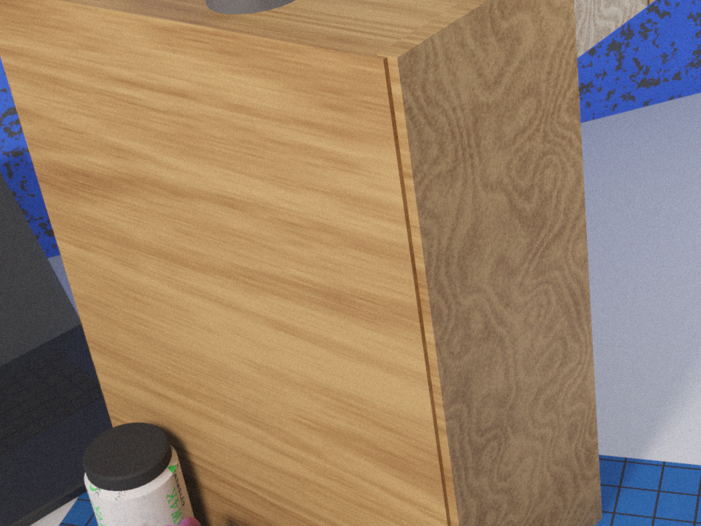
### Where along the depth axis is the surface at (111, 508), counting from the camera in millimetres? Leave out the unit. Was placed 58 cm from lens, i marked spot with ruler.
580

